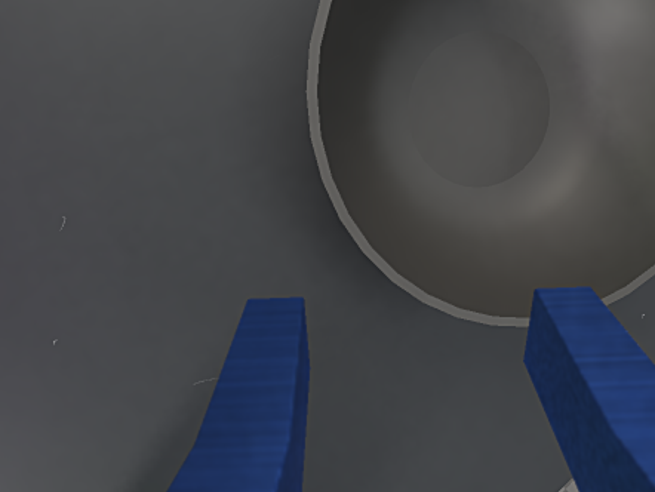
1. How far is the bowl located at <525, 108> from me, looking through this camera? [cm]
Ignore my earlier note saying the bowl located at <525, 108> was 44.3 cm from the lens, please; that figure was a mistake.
23.1 cm
